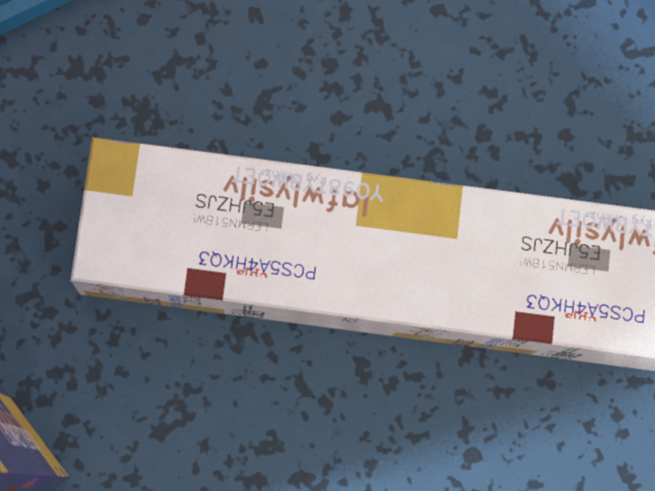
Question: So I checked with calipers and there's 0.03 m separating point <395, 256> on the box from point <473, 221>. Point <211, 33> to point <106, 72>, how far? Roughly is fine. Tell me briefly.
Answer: Straight line: 0.04 m.

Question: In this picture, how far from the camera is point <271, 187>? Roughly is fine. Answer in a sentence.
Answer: The camera is 0.53 m from point <271, 187>.

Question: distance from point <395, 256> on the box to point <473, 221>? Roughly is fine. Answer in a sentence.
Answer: It comes to 0.03 m.

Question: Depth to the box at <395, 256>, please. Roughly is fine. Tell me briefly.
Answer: Depth: 0.53 m.

